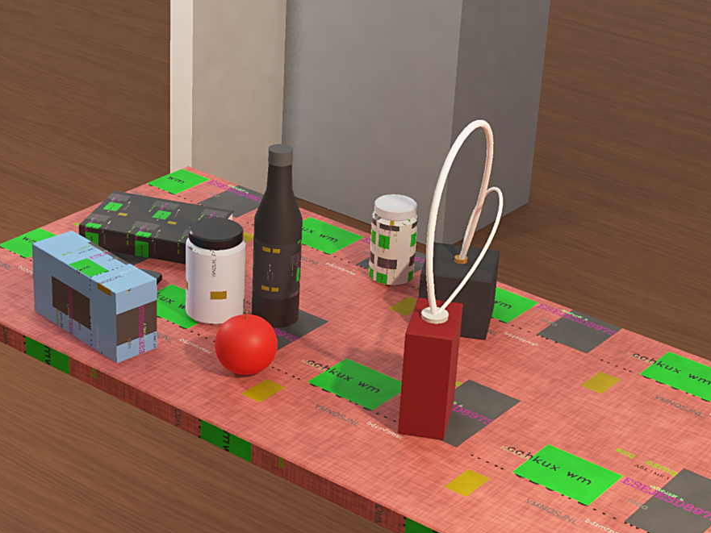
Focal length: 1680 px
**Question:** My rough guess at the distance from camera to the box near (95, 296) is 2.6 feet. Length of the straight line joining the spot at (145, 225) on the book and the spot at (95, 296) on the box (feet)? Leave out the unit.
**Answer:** 1

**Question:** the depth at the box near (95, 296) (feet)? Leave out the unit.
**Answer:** 6.6

